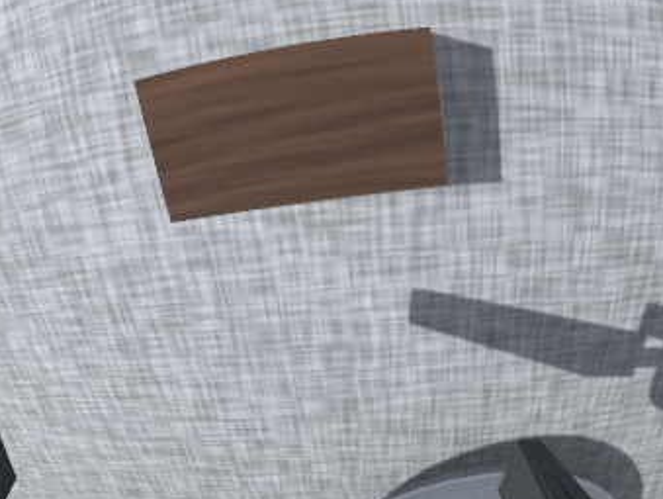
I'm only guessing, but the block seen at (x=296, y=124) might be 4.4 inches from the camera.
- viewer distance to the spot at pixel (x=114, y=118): 7.2 inches
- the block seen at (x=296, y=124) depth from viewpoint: 5.9 inches
